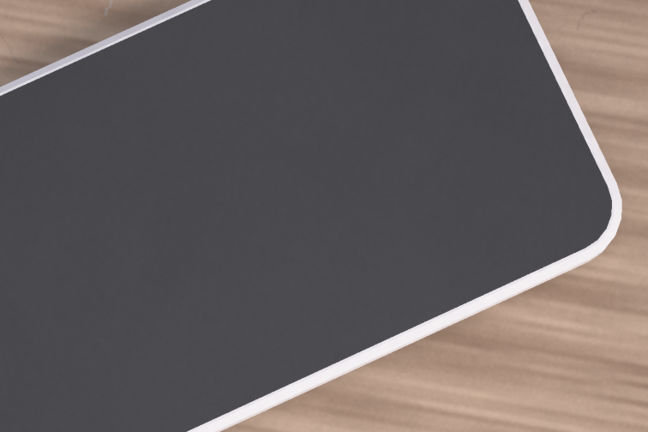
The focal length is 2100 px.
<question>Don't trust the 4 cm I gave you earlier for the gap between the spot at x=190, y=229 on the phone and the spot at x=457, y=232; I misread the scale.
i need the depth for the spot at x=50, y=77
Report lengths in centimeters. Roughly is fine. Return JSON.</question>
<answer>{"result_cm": 39}</answer>
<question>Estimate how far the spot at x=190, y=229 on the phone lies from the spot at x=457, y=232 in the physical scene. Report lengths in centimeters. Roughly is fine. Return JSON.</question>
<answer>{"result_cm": 5}</answer>
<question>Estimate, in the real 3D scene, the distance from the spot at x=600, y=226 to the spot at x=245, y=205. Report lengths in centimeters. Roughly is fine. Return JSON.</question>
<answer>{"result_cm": 7}</answer>
